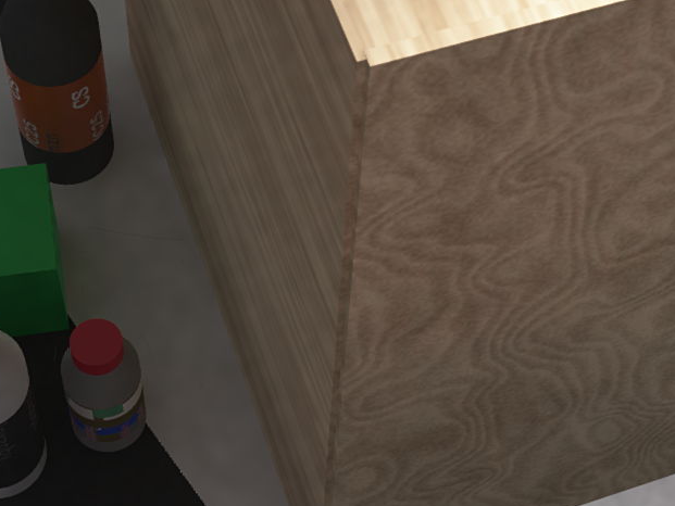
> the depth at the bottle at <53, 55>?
Its depth is about 1105 mm.
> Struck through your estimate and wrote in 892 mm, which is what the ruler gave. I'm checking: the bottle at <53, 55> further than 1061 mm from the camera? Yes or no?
No.
